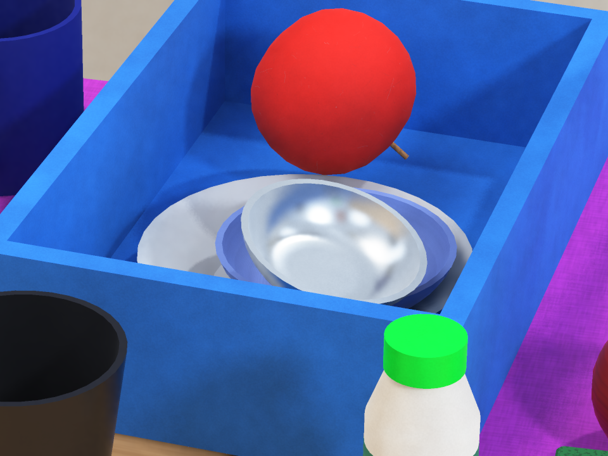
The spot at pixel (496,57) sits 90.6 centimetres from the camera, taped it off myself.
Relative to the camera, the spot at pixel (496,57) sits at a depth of 90.6 centimetres.
